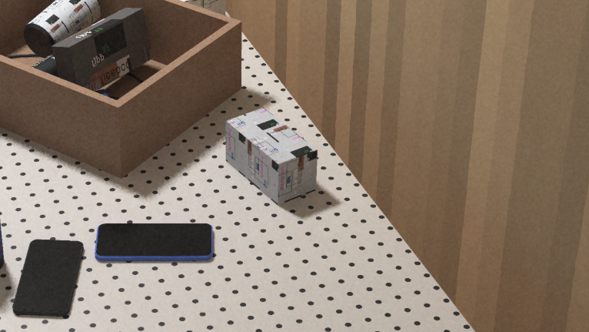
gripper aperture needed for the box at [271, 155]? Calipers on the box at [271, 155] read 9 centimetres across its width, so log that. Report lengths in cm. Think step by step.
Real span = 9.0 cm, as given
There's nothing to calculate: the width is 9.0 cm.
